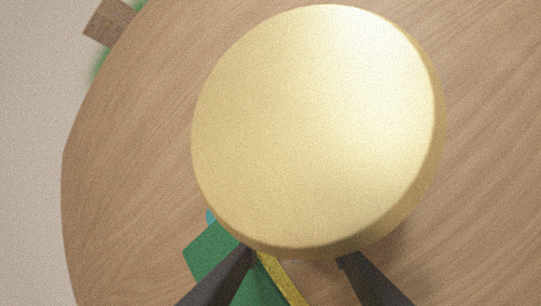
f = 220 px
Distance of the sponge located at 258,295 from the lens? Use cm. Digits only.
13.1
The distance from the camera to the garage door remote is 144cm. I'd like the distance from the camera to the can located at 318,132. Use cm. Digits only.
4.6
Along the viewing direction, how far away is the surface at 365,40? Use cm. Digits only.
4.5
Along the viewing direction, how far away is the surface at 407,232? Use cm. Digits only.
11.8
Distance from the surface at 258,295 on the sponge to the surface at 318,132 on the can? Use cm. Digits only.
13.3
